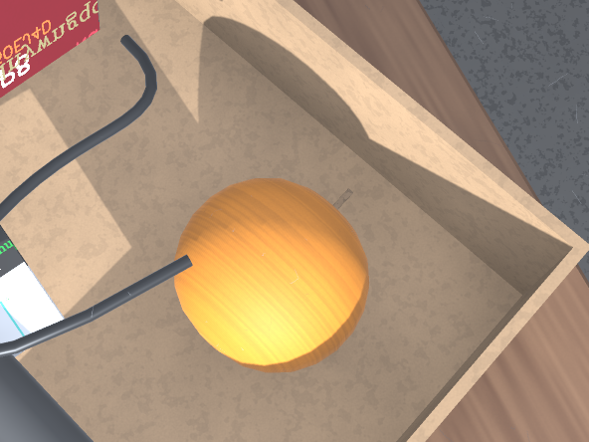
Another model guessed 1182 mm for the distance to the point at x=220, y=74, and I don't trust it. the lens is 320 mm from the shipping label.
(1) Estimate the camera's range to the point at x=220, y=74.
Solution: 418 mm
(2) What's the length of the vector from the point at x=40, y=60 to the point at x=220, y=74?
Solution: 90 mm
